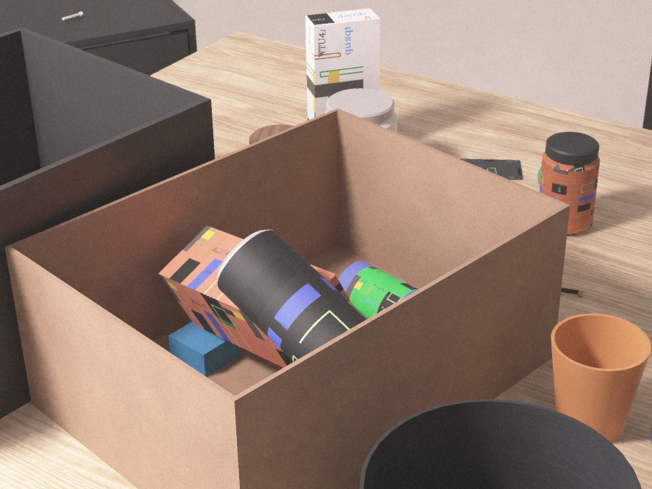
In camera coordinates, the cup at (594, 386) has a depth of 1.023 metres.
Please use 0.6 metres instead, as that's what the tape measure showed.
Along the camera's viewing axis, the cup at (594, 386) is 0.6 metres out.
